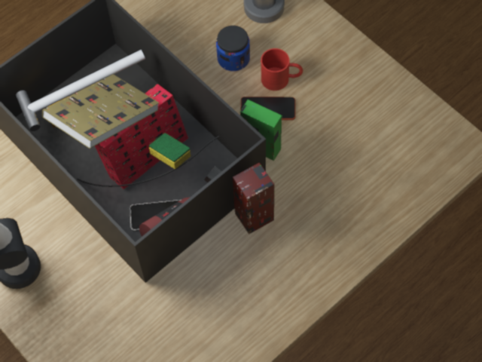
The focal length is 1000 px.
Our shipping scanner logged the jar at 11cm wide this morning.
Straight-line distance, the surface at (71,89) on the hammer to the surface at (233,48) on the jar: 55cm.
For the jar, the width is 11cm.
